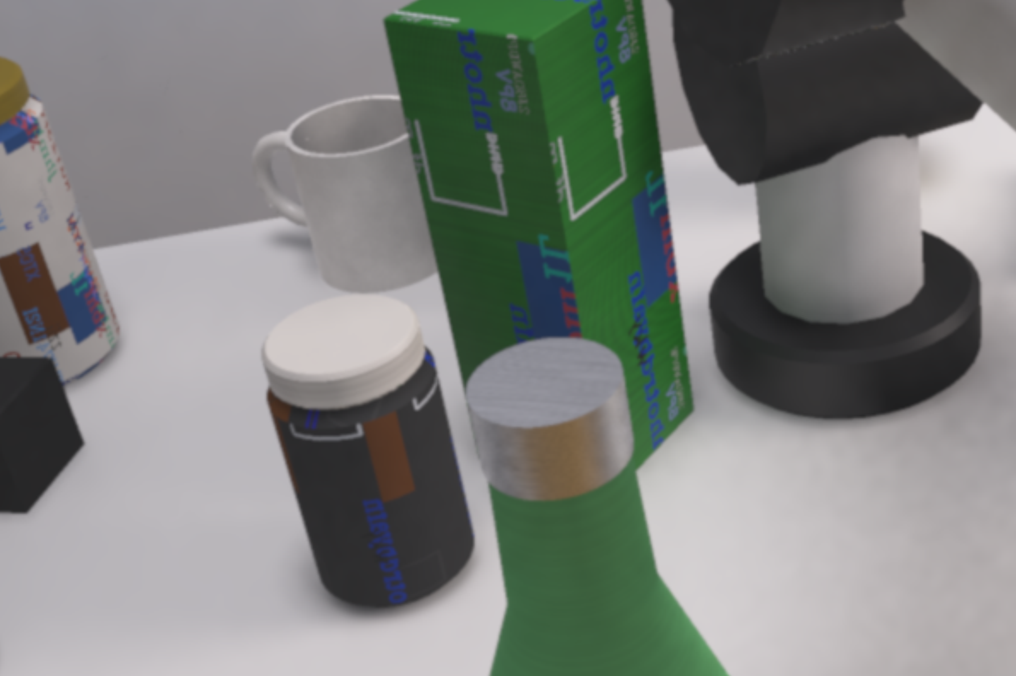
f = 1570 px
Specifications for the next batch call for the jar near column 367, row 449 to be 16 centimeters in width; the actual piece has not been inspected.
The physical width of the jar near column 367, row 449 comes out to 5.9 centimeters.
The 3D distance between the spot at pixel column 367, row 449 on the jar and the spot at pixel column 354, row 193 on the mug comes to 25.2 centimeters.
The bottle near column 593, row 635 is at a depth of 31.1 centimeters.
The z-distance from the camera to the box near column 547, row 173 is 56.2 centimeters.
